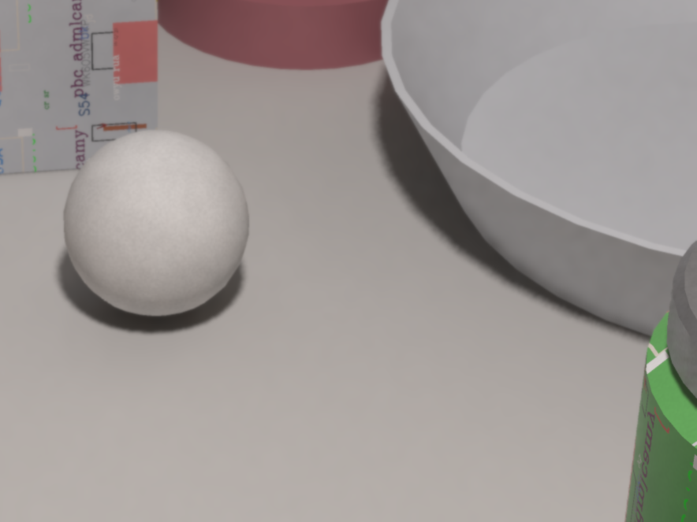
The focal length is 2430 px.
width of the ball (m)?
0.051 m

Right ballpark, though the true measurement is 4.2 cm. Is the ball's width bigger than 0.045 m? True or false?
false

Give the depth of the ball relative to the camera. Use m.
0.54 m

